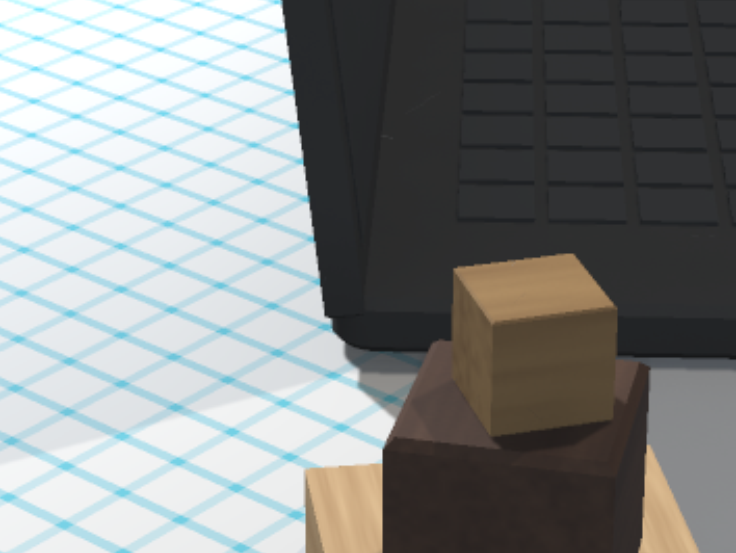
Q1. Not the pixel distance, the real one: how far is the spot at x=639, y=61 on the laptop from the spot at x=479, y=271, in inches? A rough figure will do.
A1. 12

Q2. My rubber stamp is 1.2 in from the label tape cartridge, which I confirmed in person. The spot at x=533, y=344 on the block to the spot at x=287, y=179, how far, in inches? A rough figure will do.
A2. 11

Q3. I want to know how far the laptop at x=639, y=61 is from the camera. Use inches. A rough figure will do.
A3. 26

